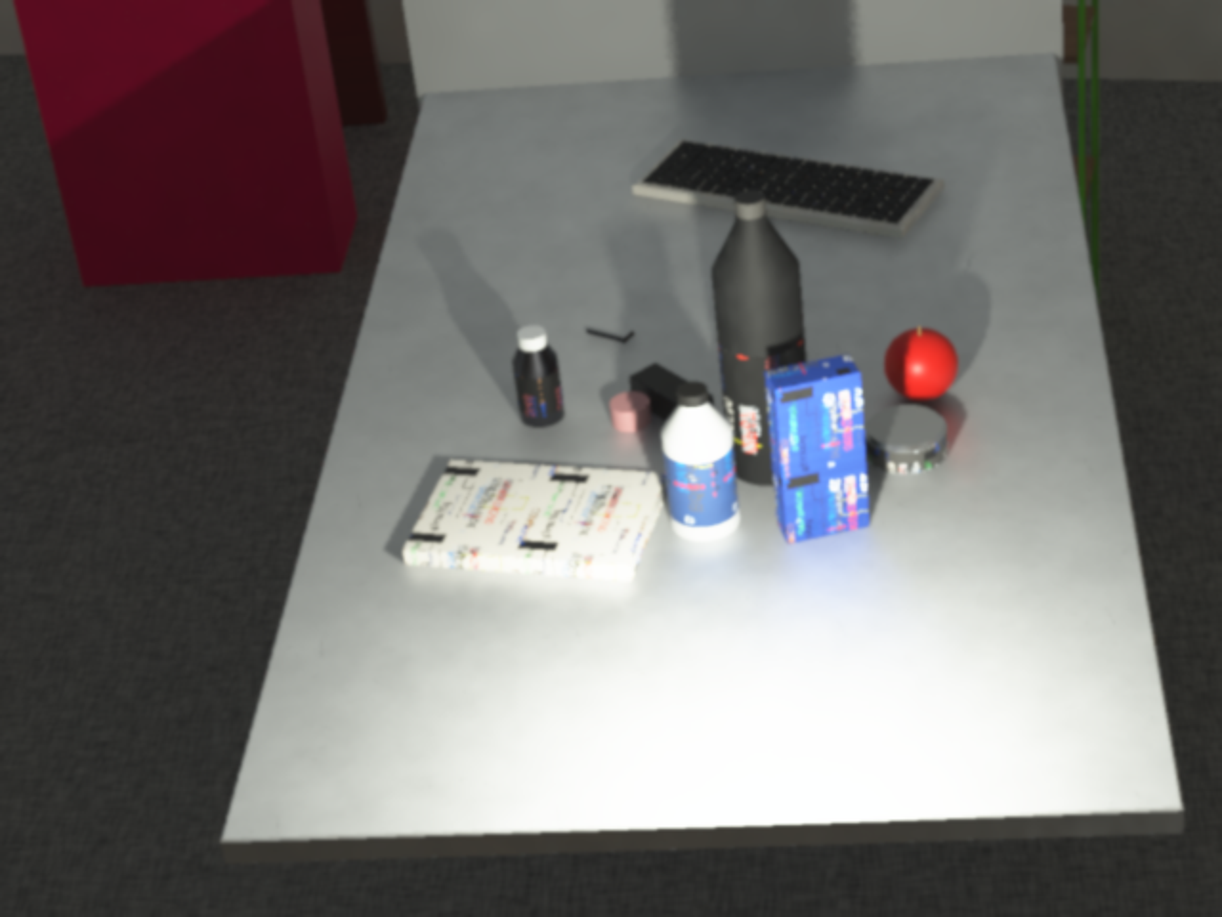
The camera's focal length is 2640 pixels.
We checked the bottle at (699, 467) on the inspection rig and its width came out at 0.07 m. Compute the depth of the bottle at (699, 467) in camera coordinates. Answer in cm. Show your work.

Real size = 7.0 cm, as given
Edge pixels: (664, 464), (734, 457)
Size in pixels = √((734 - 664)² + (464 - 457)²) = 70 px
Depth = focal length × real size / size in pixels = 2640 × 7.0 / 70 = 264.0 cm
